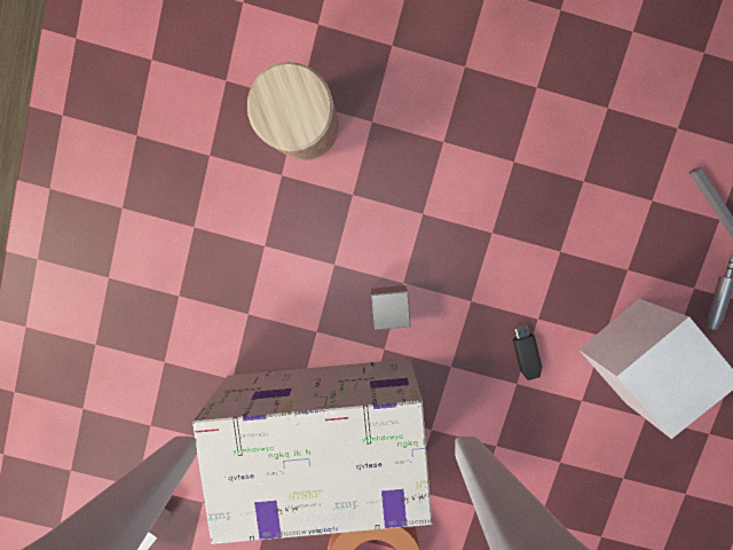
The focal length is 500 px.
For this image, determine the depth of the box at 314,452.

The box at 314,452 is at a depth of 9.9 inches.

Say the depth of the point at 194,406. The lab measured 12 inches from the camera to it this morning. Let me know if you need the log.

Along the camera's viewing axis, the point at 194,406 is 12 inches out.

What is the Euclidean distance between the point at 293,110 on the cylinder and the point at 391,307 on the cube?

Going straight from the point at 293,110 on the cylinder to the point at 391,307 on the cube covers 4.5 inches.

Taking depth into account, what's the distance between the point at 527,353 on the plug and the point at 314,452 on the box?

From the point at 527,353 on the plug to the point at 314,452 on the box it is 5.4 inches.

